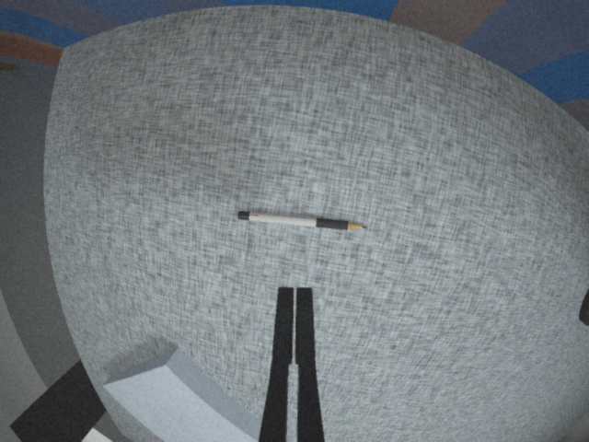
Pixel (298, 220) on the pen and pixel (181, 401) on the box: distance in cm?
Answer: ~28.3cm
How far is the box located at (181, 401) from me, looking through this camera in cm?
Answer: ~23.7cm
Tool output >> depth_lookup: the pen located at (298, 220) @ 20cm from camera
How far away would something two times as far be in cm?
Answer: 40cm
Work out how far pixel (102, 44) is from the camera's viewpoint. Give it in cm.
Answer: ~18.8cm
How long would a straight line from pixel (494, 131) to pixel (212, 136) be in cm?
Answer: ~26.2cm
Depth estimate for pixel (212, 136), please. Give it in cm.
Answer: ~20.1cm
